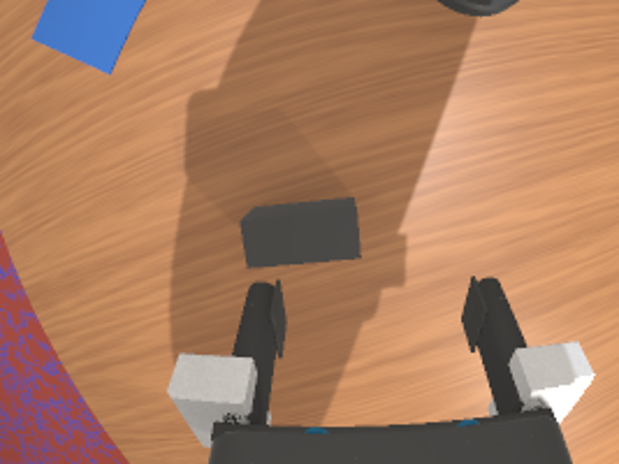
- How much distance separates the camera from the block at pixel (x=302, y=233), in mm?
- 243 mm.
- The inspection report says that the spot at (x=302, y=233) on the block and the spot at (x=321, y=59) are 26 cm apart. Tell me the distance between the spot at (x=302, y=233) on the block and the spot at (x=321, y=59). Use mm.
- 260 mm.
